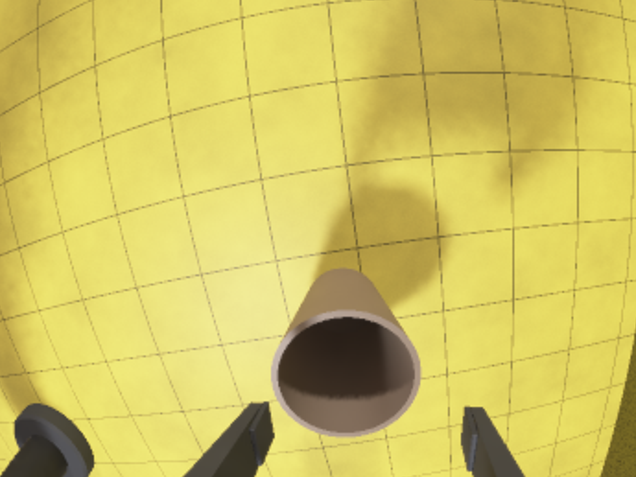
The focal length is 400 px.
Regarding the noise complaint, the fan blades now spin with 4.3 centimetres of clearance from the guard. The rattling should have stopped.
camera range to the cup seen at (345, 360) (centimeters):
22.8
